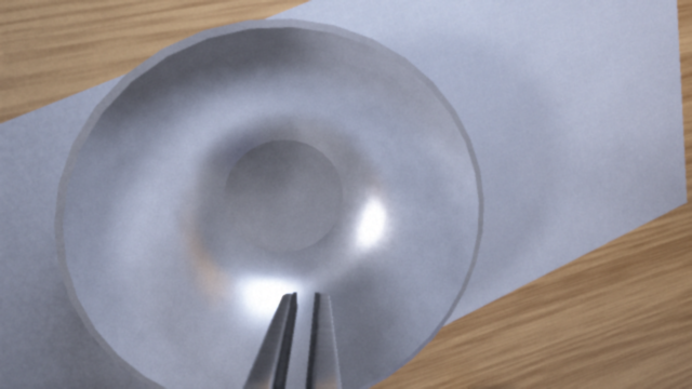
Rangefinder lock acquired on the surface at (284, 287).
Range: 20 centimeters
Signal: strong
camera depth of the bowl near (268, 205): 19.4 centimeters.
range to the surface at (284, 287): 20 centimeters.
